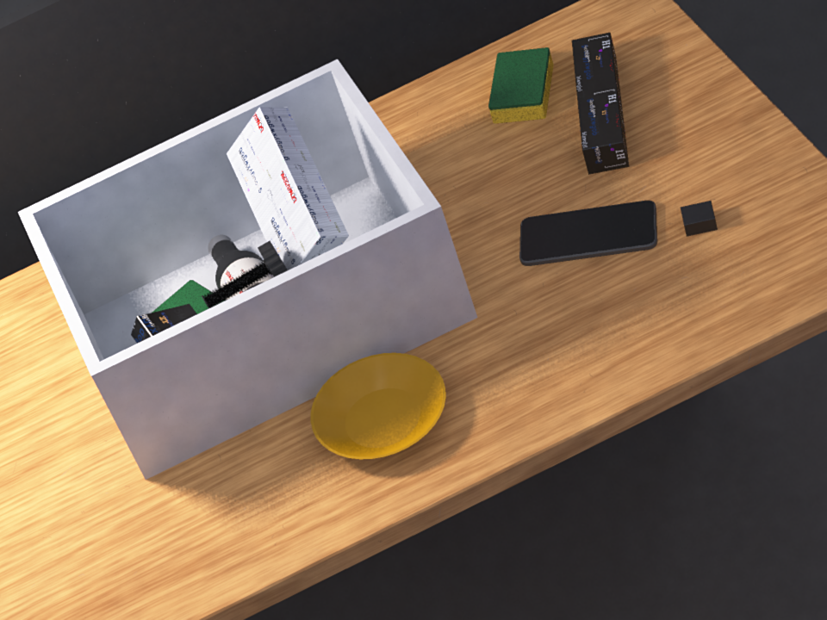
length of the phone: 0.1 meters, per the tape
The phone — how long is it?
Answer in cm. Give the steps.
Physical size = 10.0 cm (given)
Answer: 10.0 cm
